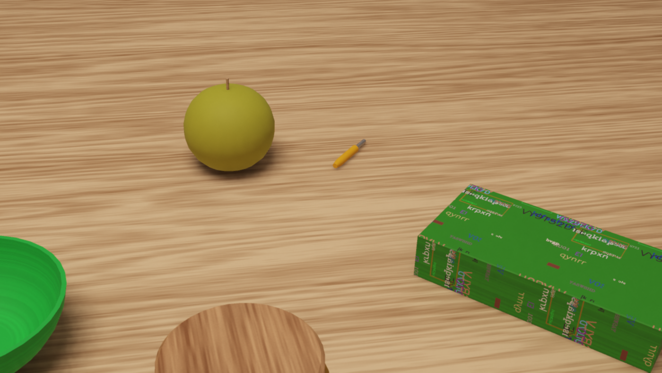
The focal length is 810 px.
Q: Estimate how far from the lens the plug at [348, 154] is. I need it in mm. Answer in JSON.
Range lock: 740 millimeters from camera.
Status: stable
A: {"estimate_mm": 740}
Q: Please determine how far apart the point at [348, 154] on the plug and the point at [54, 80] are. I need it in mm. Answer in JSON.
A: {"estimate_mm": 347}
